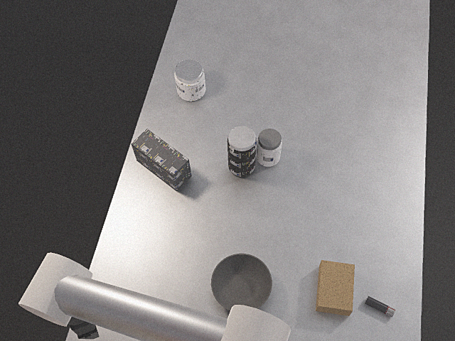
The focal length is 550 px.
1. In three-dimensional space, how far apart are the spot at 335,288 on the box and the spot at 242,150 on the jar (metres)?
0.41m.
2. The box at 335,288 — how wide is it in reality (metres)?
0.08m.
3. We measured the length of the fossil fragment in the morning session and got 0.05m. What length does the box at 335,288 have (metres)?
0.12m.
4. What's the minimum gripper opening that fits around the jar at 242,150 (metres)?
0.07m.
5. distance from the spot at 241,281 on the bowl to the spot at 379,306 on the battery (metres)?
0.34m.
